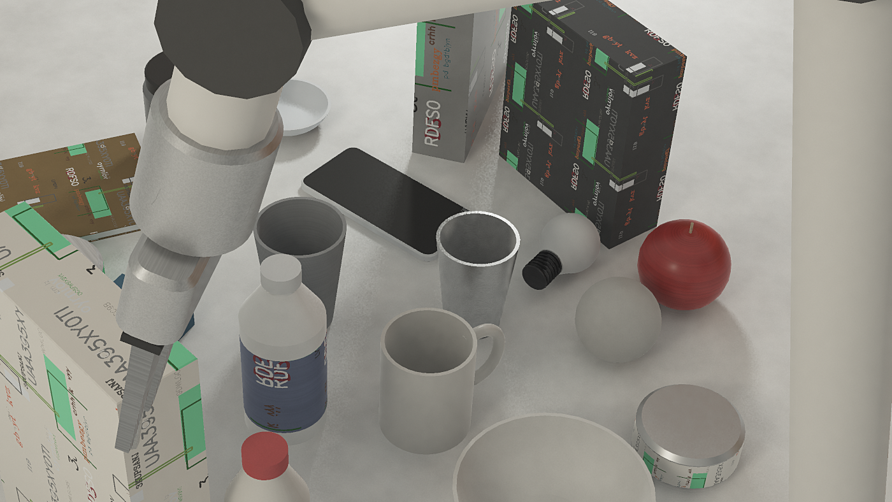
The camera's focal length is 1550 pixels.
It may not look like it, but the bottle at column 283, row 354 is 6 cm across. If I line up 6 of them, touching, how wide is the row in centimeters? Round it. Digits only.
36
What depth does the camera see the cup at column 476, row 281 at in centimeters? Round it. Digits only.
116
